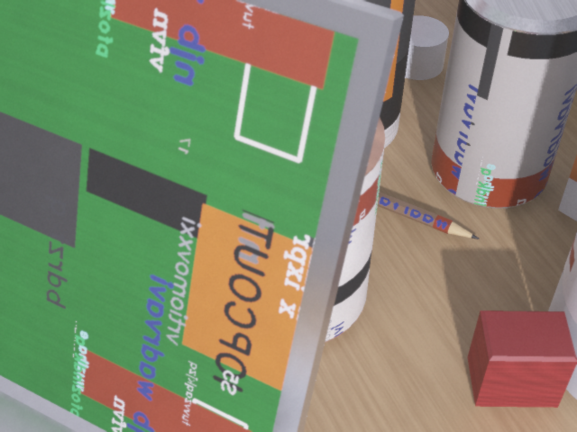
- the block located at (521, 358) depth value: 0.373 m
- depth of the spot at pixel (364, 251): 0.392 m
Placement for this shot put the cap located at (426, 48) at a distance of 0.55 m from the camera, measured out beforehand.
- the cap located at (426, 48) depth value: 0.55 m
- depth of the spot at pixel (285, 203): 0.286 m
